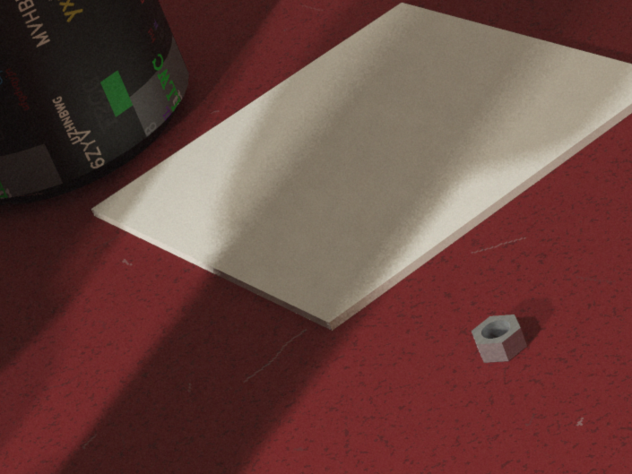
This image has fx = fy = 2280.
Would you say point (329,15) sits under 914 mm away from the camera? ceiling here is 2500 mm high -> Yes.
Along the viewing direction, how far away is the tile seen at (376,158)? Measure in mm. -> 561
